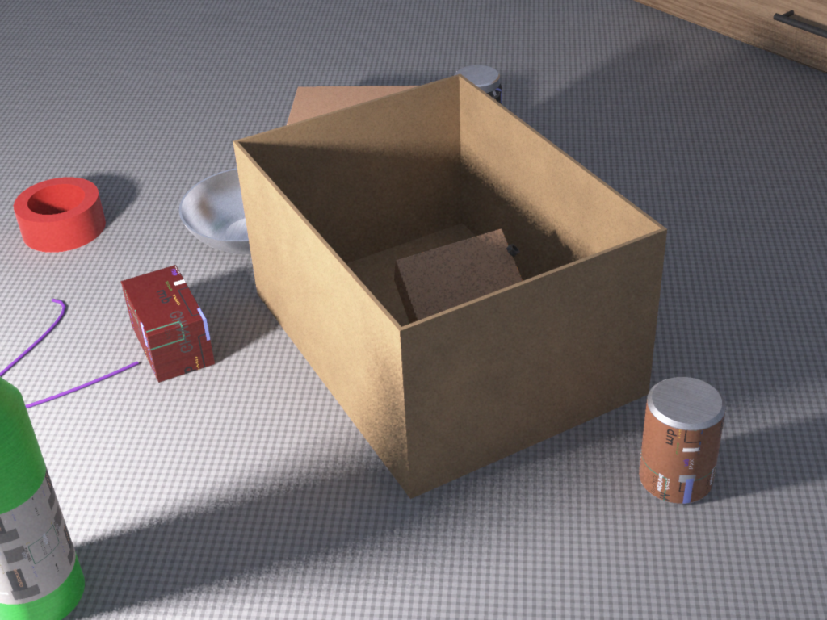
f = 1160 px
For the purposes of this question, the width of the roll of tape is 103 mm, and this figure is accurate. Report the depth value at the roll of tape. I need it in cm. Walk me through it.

Physical size = 10.3 cm (your figure)
Endpoints: (18, 225), (101, 204)
Size in the image = sqrt((101 - 18)^2 + (225 - 204)^2) = 86 px
Depth = focal length * physical size / size in the image = 1160 * 10.3 / 86 = 138.9 cm
